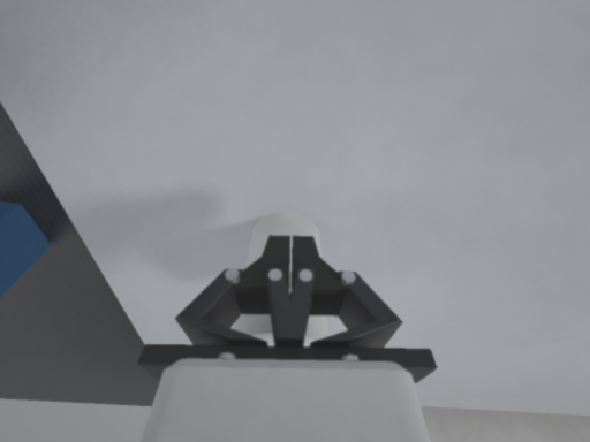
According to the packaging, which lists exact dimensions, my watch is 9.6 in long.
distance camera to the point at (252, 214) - 7.1 in
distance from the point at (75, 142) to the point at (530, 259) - 13.1 in
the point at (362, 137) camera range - 5.5 in
